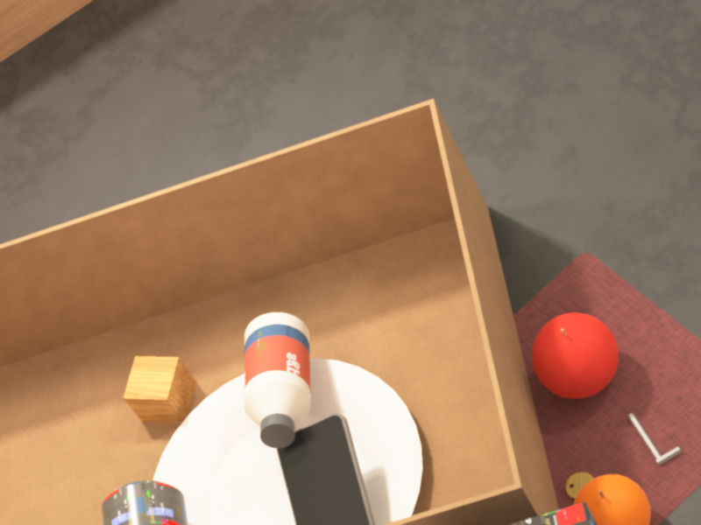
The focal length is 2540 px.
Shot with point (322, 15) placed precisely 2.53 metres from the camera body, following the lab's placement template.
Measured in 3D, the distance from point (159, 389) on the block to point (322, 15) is 0.46 metres.
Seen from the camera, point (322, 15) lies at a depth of 2.53 metres.
